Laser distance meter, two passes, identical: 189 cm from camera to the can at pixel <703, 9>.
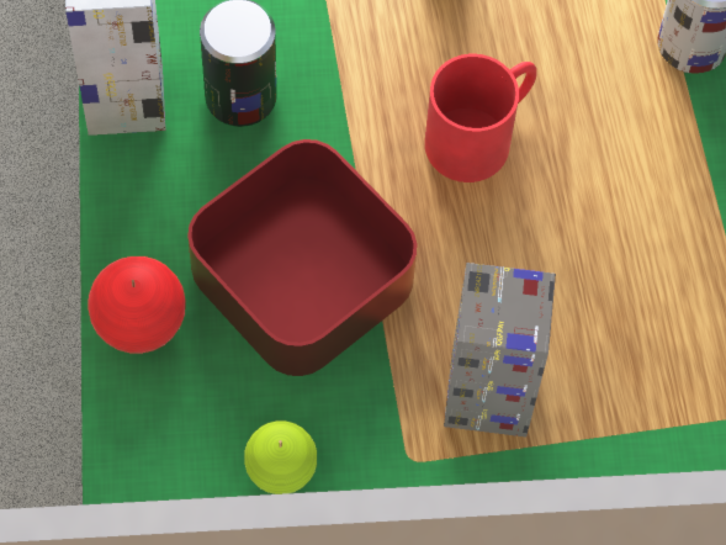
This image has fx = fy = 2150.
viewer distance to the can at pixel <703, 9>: 189 cm
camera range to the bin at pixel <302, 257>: 190 cm
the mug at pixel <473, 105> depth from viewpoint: 196 cm
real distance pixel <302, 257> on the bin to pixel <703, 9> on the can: 42 cm
